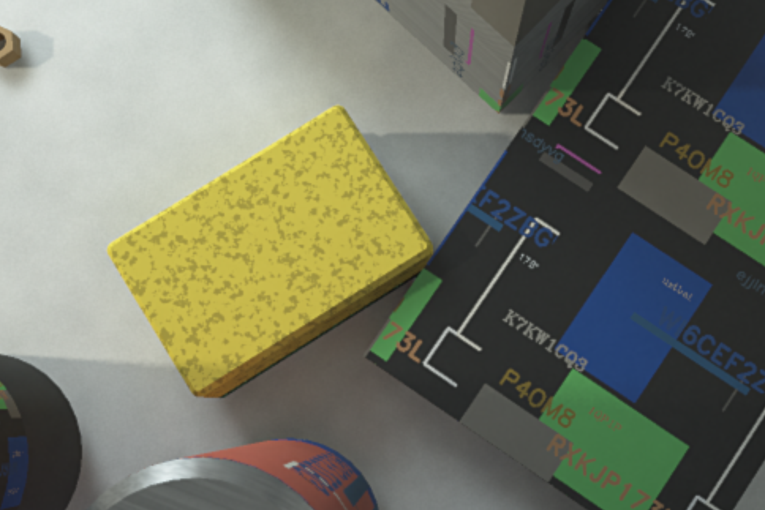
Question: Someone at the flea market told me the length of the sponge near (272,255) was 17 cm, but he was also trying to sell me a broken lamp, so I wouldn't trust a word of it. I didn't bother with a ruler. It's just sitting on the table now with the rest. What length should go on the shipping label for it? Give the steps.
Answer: Distance from the camera ≈ 27.0 cm
Opposite edges: (153, 328), (392, 181)
Apparent span = √((392 − 153)² + (328 − 181)²) = 281 px
Focal length ≈ 810 px
True span = distance from the camera × apparent span / focal length = 27.0 × 281 / 810 = 9.4 cm
